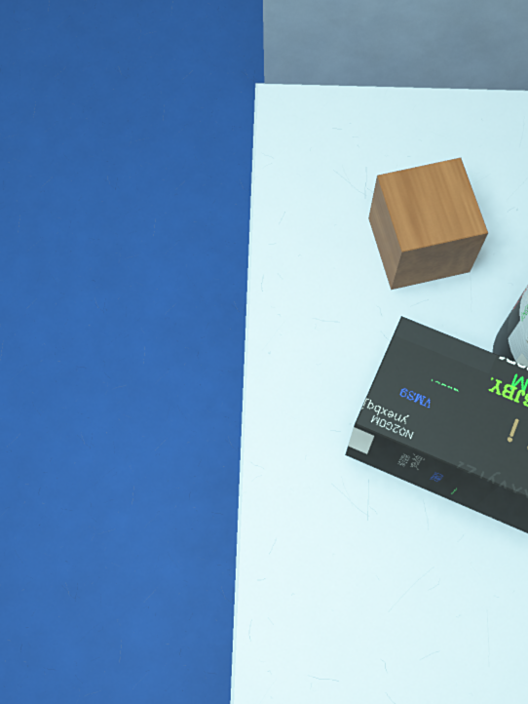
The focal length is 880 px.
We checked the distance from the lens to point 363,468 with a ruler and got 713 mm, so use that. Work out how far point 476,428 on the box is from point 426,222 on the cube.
179 mm
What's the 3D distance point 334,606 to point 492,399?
I get 200 mm.
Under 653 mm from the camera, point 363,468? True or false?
False.
